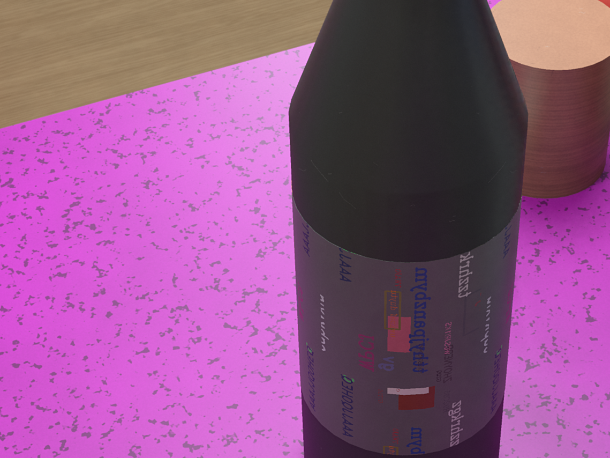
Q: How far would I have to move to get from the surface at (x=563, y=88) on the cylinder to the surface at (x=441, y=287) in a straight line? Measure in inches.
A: It's about 6.6 in.
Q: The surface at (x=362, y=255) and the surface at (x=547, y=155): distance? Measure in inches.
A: About 7.4 in, straight-line.
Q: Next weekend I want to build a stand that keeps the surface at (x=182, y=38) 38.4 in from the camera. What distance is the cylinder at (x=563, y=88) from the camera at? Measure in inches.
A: Depth: 21.4 in.
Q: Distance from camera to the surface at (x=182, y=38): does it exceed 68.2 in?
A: yes
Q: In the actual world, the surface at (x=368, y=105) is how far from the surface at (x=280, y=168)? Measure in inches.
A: Close to 8.9 in.
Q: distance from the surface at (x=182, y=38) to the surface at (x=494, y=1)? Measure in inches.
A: approx 57.9 in
